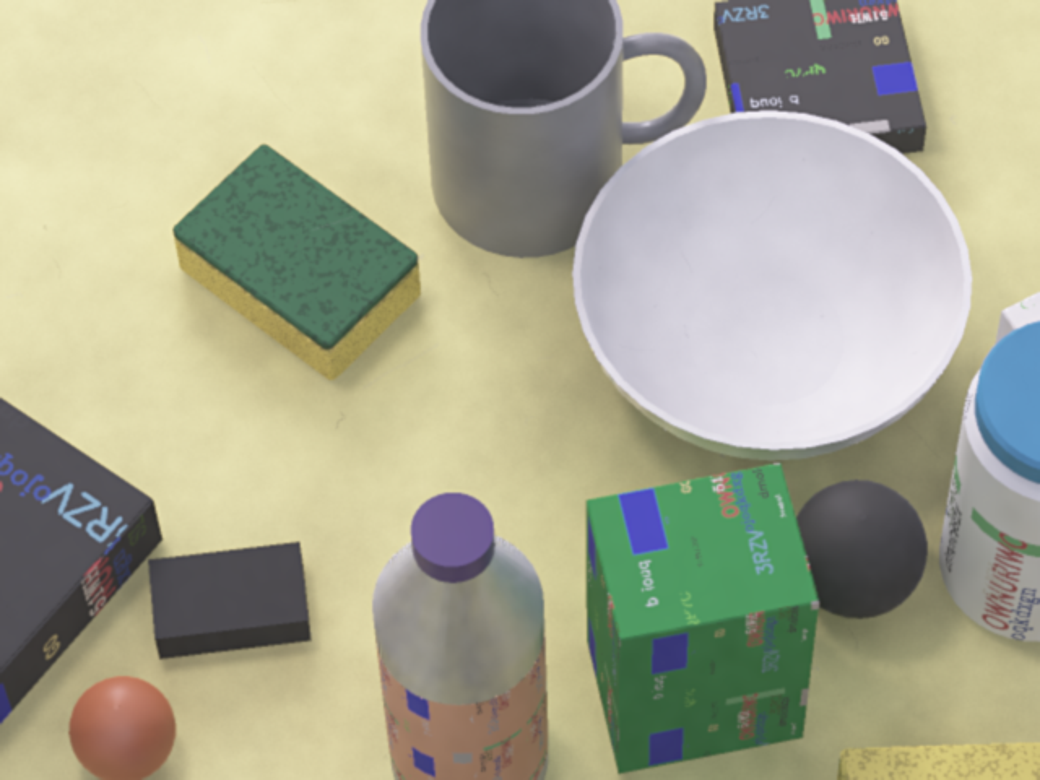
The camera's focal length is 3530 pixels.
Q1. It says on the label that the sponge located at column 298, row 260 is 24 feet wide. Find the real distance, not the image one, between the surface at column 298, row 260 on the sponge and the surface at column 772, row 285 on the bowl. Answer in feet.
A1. roughly 0.7 feet

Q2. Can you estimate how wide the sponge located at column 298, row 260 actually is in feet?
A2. It looks closer to 0.2 feet, so I'd double-check that 24 feet.

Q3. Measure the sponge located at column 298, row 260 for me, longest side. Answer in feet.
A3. roughly 0.3 feet

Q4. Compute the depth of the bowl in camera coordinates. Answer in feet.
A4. roughly 5 feet

